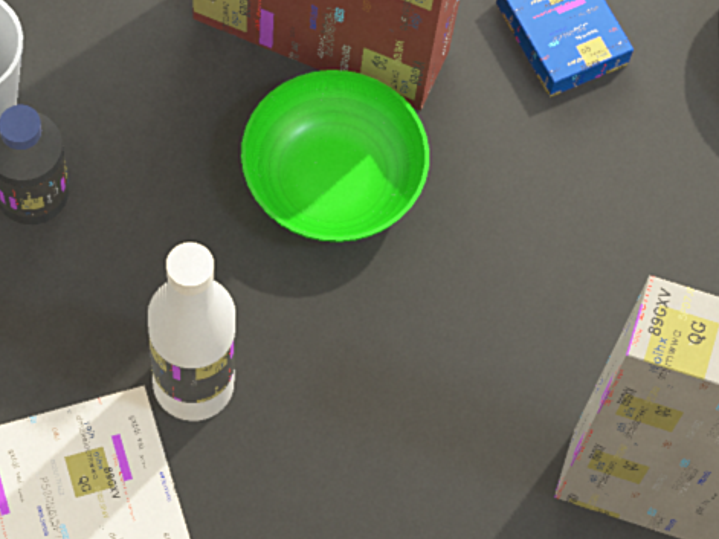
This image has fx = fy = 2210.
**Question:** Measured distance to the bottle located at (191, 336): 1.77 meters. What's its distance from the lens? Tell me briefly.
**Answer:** The bottle located at (191, 336) sits 1.77 meters from the camera.

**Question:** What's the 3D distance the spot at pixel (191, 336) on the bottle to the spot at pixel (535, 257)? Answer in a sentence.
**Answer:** Between the spot at pixel (191, 336) on the bottle and the spot at pixel (535, 257), the distance is 0.39 meters.

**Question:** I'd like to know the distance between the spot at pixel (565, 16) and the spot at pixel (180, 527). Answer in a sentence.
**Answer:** From the spot at pixel (565, 16) to the spot at pixel (180, 527) it is 0.6 meters.

